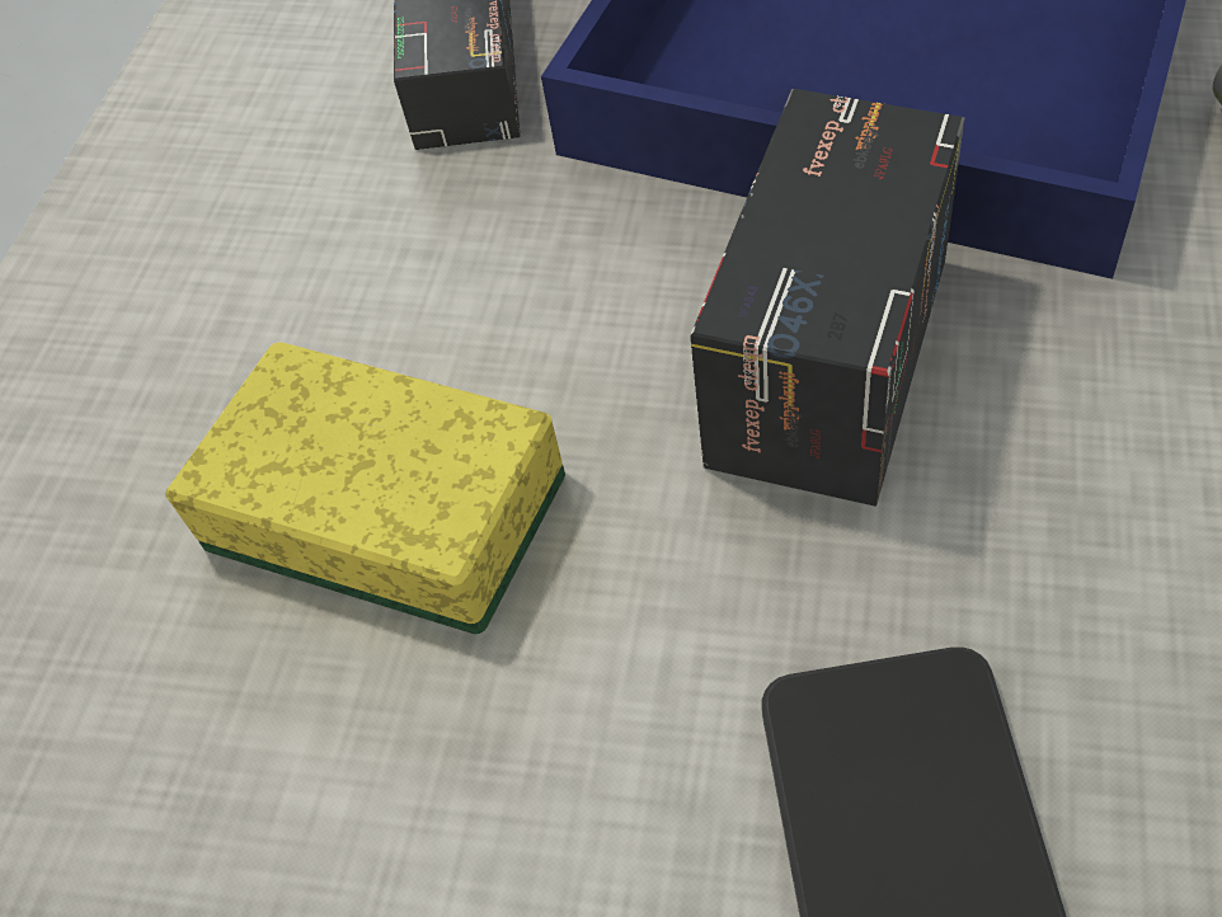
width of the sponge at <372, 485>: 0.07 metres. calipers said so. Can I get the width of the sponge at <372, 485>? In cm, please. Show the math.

Actual size ≈ 7.0 cm (as stated)
There's nothing to calculate: the width is 7.0 cm.
